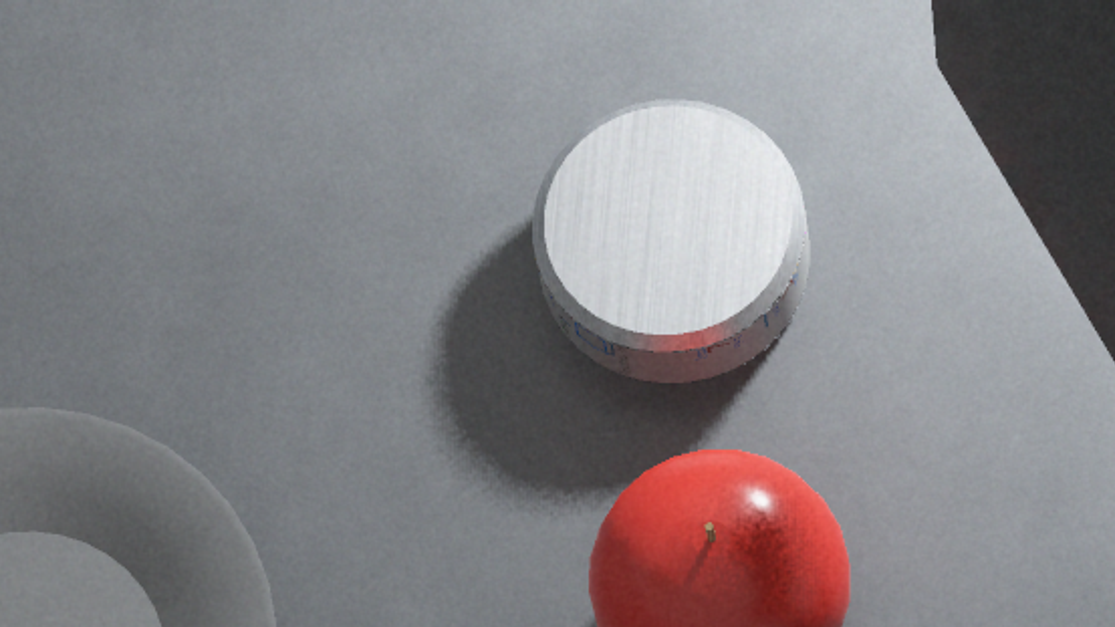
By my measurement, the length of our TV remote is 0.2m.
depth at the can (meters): 2.05
